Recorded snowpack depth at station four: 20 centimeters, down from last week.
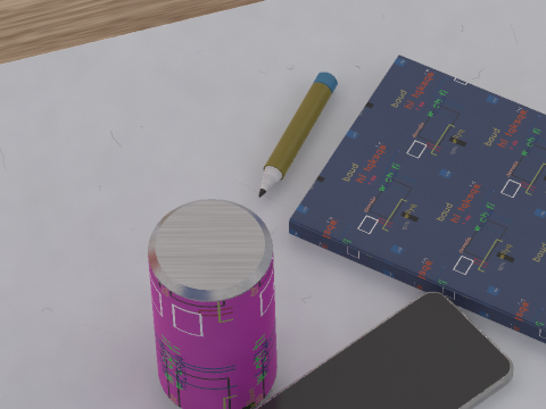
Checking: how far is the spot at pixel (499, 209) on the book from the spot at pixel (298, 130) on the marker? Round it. Around 13 centimeters, point to point.
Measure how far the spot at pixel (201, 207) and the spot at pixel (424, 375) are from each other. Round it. They're about 17 centimeters apart.
